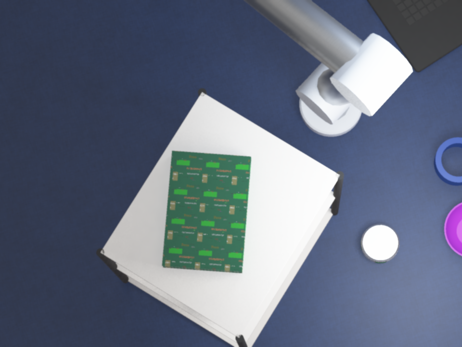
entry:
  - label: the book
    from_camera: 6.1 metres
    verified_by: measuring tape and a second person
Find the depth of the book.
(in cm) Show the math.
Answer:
Distance from the camera = 610.0 cm (from the question)
No estimate is needed, so the answer is 610.0 cm.
